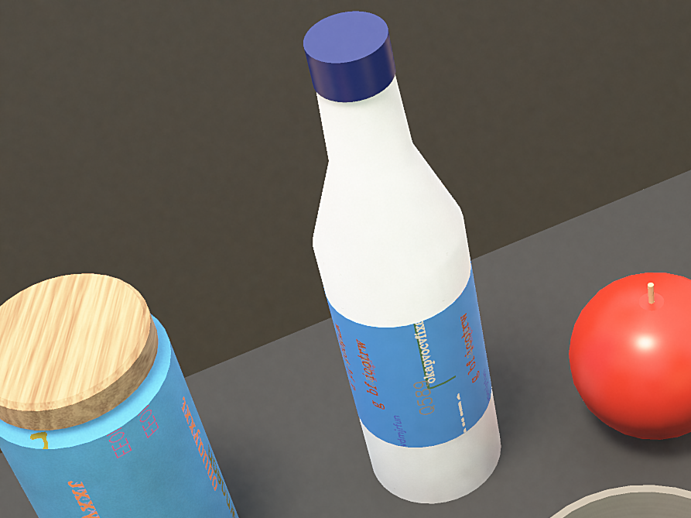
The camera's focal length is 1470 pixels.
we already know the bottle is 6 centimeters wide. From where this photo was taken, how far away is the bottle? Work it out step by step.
Physical size ≈ 6.0 cm (given)
Edge pixels: (319, 270), (467, 244)
Apparent size = √((467 - 319)² + (270 - 244)²) = 150 px
Distance from the camera = focal length × physical size / apparent size = 1470 × 6.0 / 150 = 58.8 cm
